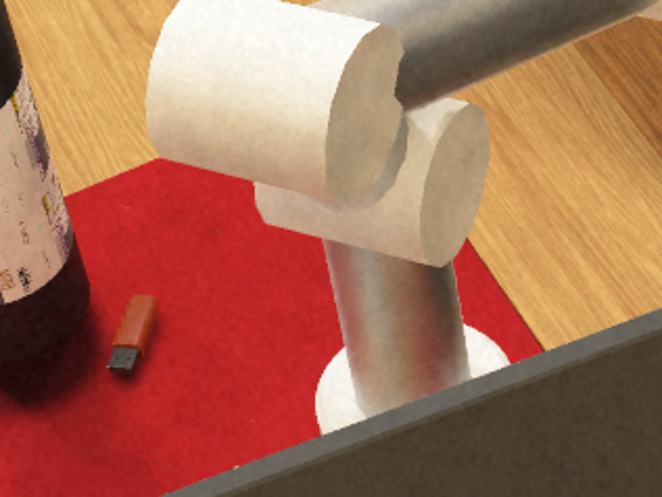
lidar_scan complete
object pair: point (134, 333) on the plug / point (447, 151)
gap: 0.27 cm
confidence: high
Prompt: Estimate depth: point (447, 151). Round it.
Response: ~1.15 m

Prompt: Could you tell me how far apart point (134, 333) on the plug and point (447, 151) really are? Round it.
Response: It looks closer to 0.27 m, so I'd double-check that 0.27 cm.

